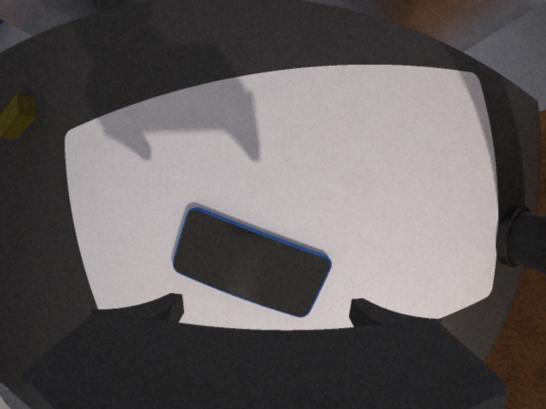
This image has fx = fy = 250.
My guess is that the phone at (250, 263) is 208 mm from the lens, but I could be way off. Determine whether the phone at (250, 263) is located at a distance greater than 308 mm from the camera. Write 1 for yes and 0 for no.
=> 0
